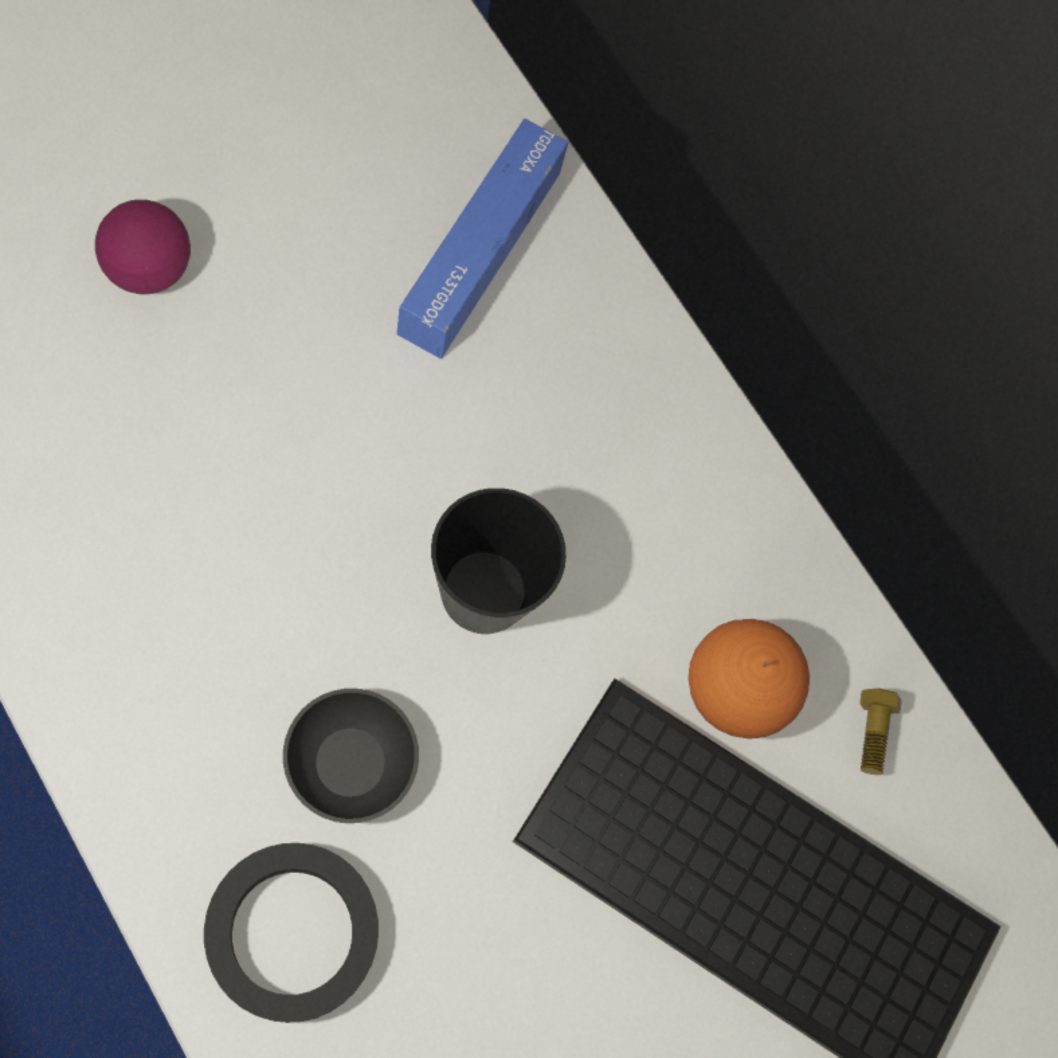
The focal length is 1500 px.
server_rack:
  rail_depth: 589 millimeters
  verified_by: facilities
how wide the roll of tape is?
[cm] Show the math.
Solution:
Distance from the camera ≈ 93.8 cm
Edges: (204, 933), (377, 933)
Size in pixels = 377 − 204 = 173 px
Actual size = distance from the camera × size in pixels ÷ focal length = 93.8 × 173 ÷ 1500 = 10.8 cm
